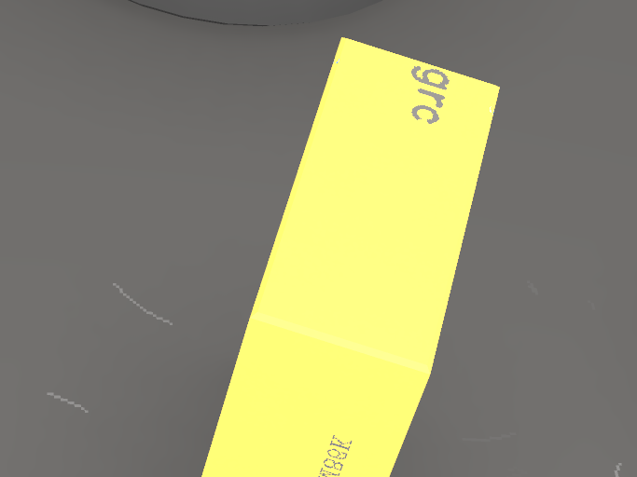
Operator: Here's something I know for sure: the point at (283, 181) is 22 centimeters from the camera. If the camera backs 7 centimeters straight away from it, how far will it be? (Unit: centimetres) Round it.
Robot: 29 centimeters
